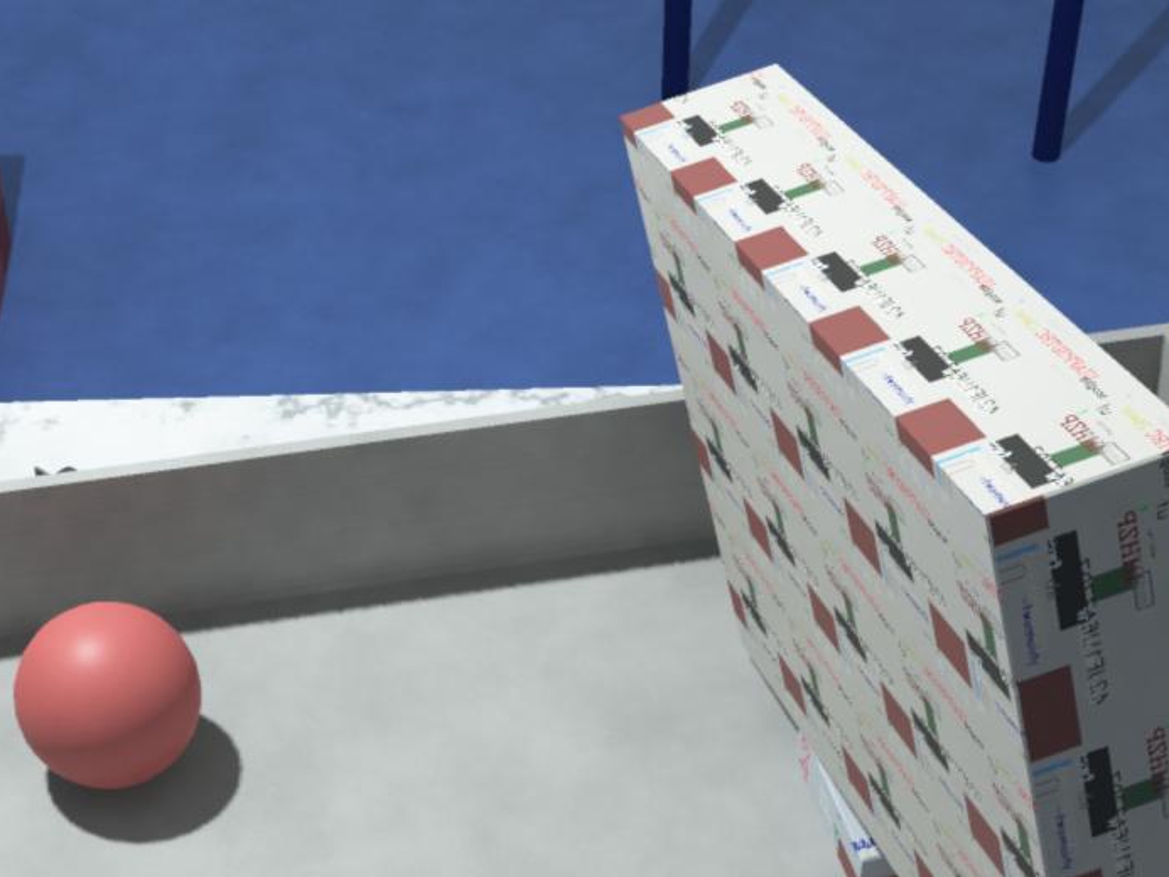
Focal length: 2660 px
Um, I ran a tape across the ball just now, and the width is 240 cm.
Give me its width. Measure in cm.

About 6.5 cm, going by the photo. Is 240 cm a typo?

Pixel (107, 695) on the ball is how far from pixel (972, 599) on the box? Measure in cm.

35.8 cm

